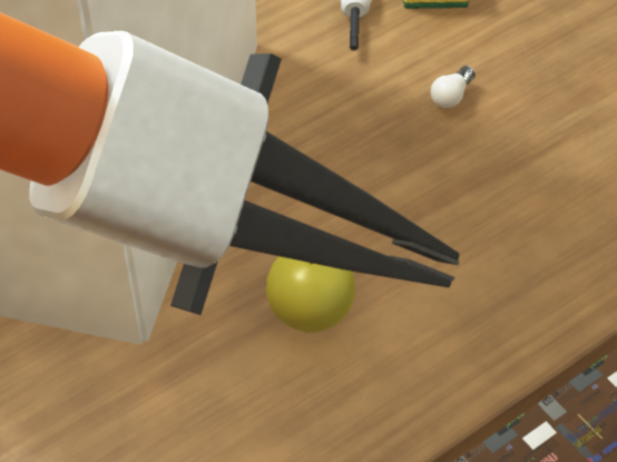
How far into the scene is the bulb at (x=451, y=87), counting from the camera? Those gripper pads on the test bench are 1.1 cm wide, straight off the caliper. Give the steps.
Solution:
True size ≈ 2.2 cm
Edges: (448, 75), (461, 100)
Apparent size = √((461 - 448)² + (100 - 75)²) = 28 px
Focal length ≈ 1180 px
Depth = focal length · true size / apparent size = 1180 · 2.2 / 28 = 92.7 cm
